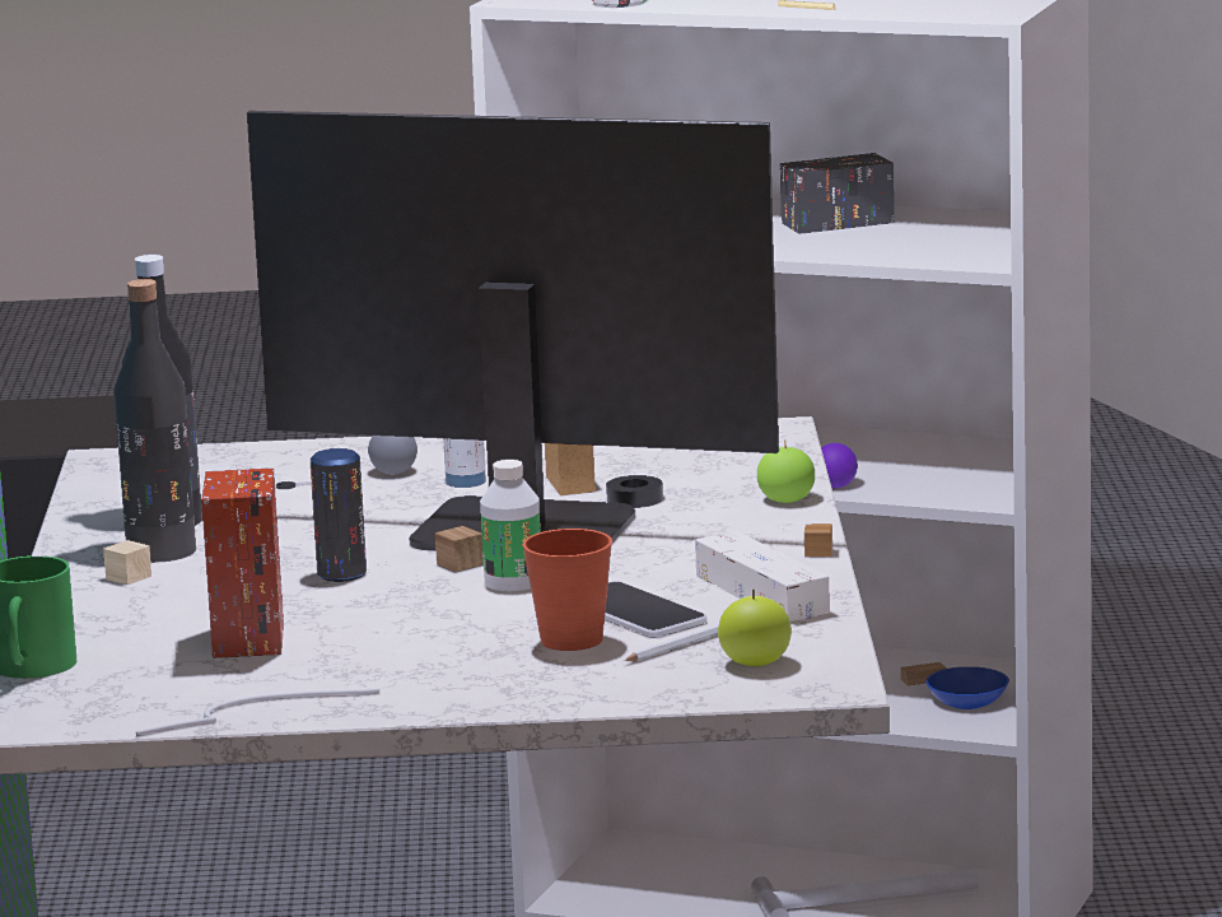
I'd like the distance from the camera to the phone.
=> 4.17 metres.
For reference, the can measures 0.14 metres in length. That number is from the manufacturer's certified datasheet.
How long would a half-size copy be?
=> 0.07 metres.
